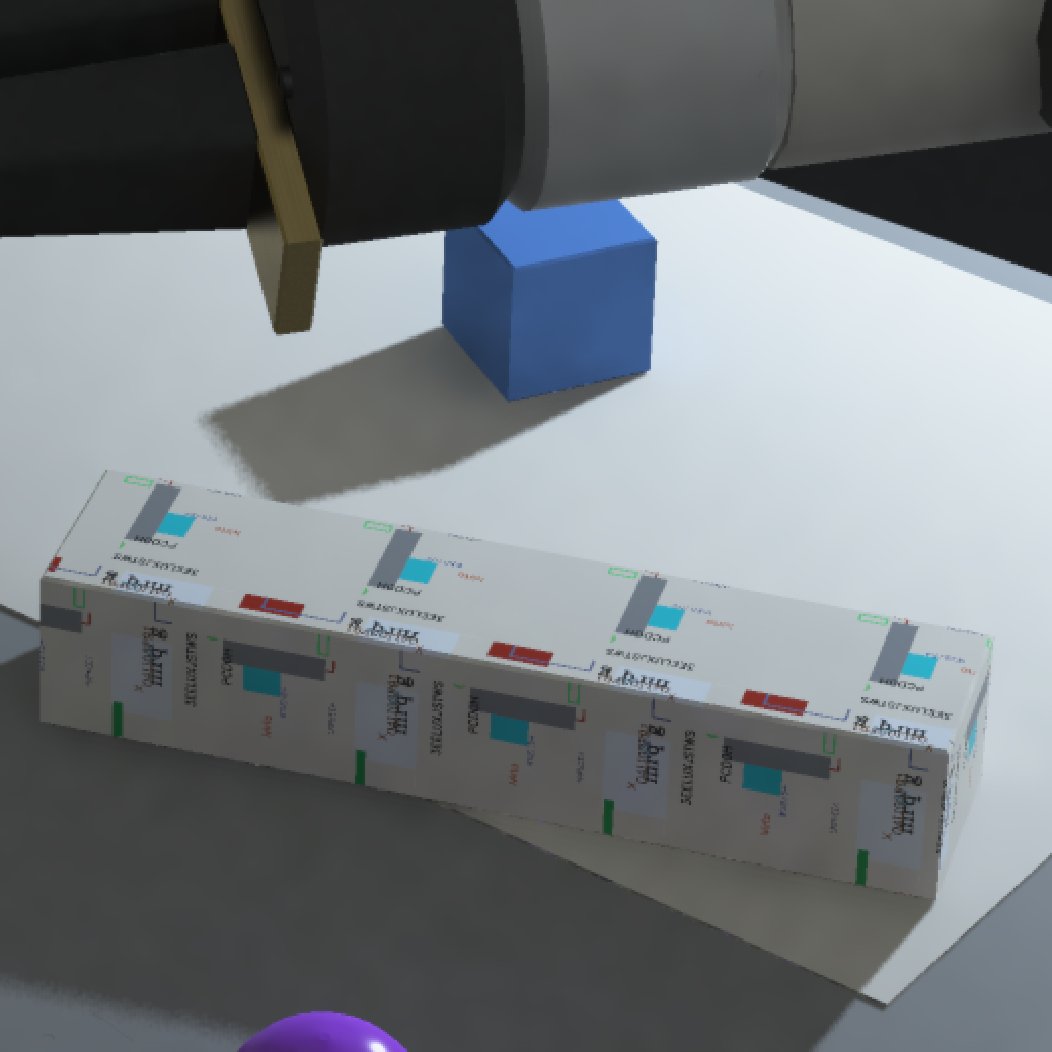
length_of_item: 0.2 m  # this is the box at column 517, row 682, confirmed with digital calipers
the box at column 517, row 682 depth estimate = 1.3 m
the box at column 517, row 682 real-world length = 0.2 m
